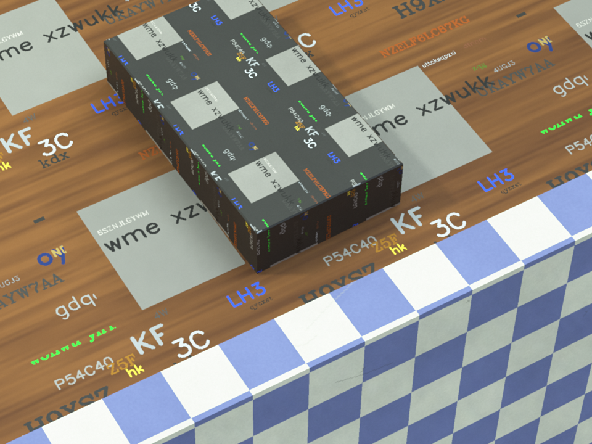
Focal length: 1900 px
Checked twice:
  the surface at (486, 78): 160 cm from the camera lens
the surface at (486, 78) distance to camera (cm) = 160
